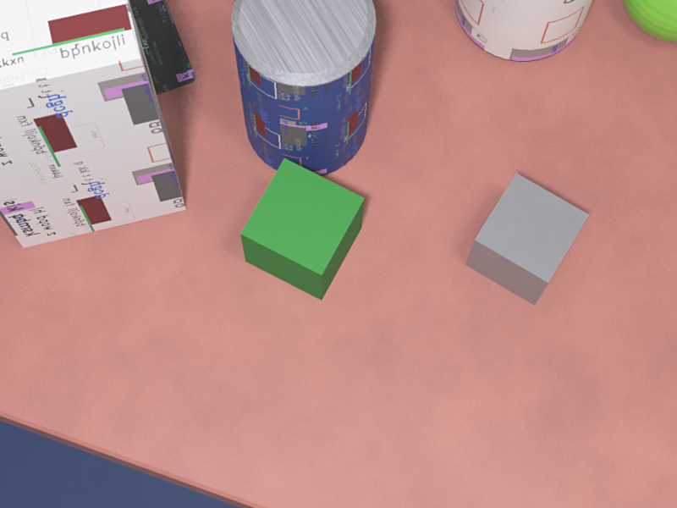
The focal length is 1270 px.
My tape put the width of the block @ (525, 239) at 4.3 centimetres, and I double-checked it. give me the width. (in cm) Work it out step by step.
Real span ≈ 4.3 cm (as stated)
No estimate is needed, so the answer is 4.3 cm.
